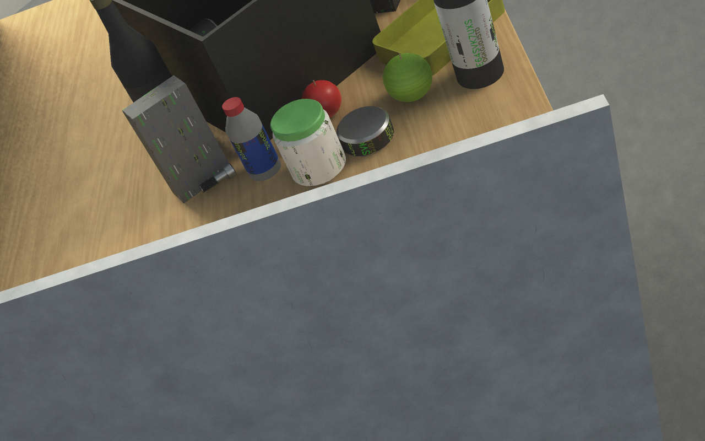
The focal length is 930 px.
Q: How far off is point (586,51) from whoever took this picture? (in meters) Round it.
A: 2.7
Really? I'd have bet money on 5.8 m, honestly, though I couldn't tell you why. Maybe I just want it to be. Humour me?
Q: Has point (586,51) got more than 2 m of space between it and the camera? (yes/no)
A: Yes
